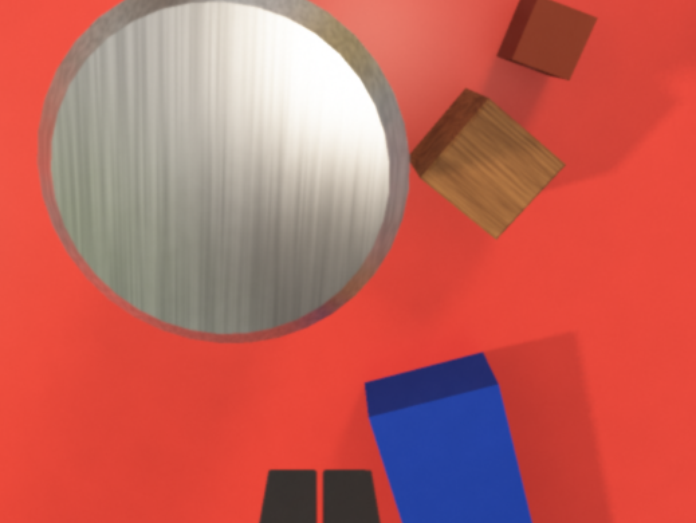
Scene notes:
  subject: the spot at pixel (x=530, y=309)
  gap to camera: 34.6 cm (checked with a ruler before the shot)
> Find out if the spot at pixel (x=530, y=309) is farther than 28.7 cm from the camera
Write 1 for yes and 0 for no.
1
